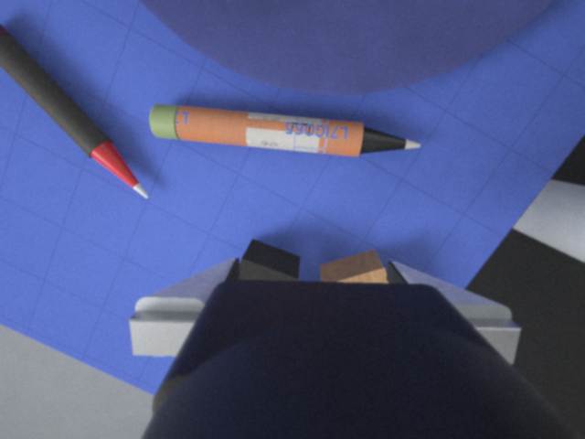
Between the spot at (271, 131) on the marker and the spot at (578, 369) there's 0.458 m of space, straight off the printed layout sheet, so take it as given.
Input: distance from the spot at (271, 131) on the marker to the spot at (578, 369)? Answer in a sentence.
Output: You said it's 0.458 m.
